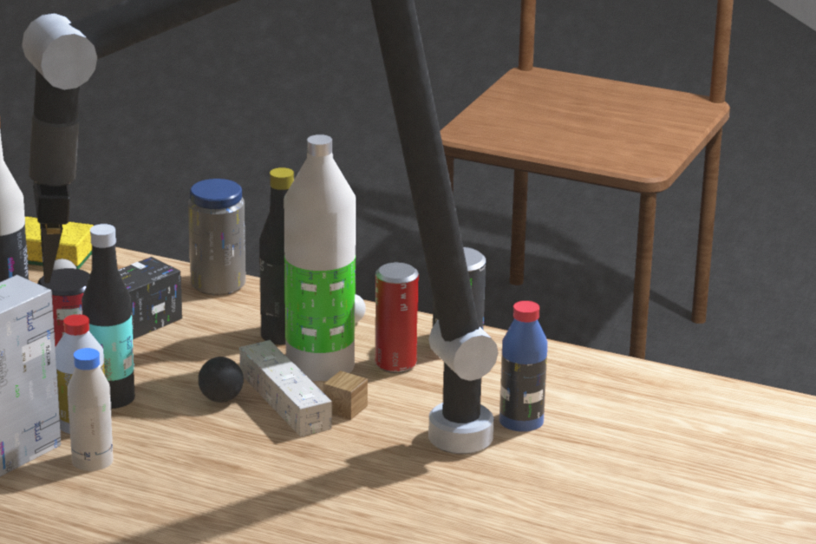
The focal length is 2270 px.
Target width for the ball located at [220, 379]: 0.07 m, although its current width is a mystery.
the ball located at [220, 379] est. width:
0.06 m
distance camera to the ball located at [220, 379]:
2.78 m
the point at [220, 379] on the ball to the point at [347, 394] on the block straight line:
0.16 m
